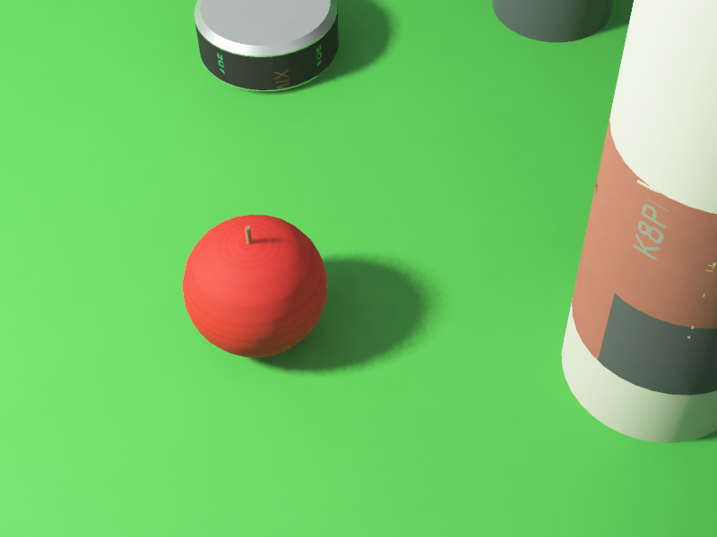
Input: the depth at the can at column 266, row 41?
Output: about 0.664m
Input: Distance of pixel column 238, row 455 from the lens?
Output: about 0.532m
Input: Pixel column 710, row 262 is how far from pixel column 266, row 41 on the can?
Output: about 0.321m
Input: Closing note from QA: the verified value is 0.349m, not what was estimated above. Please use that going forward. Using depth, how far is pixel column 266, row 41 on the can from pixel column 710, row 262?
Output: 0.349m
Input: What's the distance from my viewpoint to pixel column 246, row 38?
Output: about 0.724m
